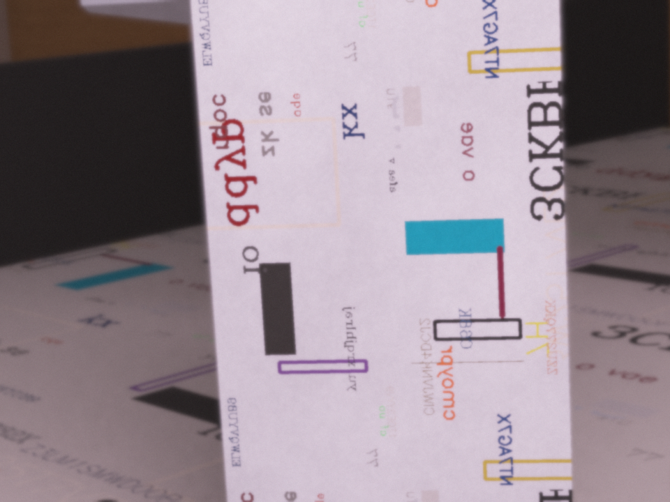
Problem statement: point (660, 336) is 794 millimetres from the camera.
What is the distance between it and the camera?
794 millimetres

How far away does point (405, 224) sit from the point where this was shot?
395 millimetres

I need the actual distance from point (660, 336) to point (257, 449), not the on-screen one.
423 millimetres

